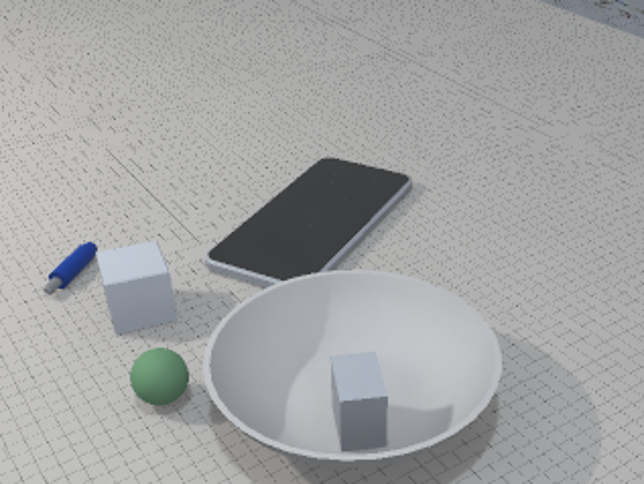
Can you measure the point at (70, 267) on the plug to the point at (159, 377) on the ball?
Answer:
13 centimeters
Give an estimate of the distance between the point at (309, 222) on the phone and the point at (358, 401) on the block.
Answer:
19.2 centimeters
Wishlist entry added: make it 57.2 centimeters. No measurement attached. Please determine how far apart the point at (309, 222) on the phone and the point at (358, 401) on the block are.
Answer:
19.2 centimeters
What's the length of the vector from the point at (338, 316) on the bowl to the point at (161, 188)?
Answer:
20.2 centimeters
